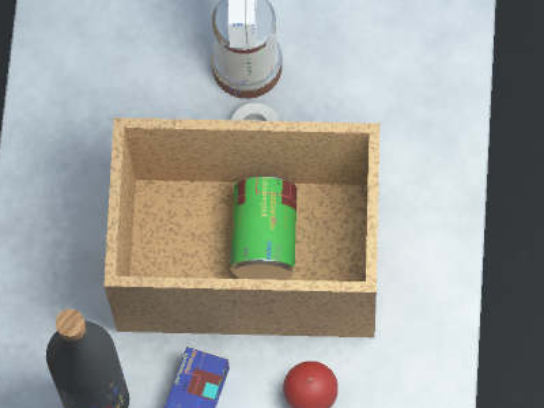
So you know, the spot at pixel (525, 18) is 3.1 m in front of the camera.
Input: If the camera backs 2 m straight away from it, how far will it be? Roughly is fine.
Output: 5.1 m
